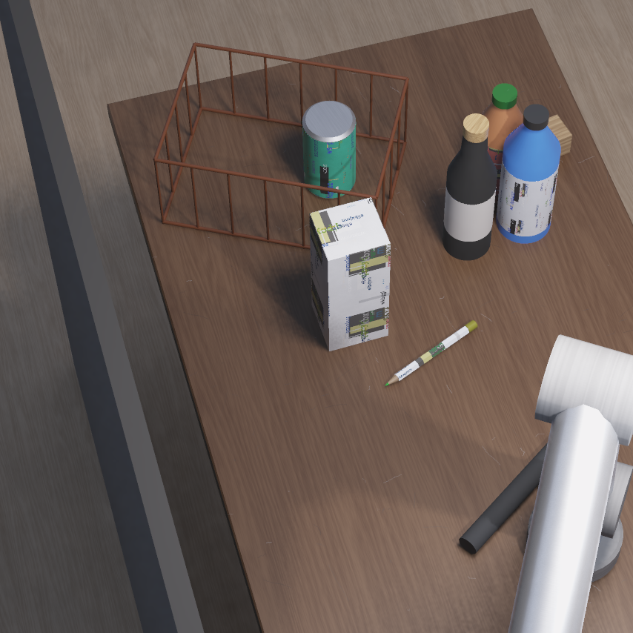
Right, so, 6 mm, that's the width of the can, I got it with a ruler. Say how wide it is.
It looks closer to 6 centimetres, so I'd double-check that 6 mm.
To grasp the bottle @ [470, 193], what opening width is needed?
Roughly 6 centimetres
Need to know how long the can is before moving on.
Roughly 11 centimetres
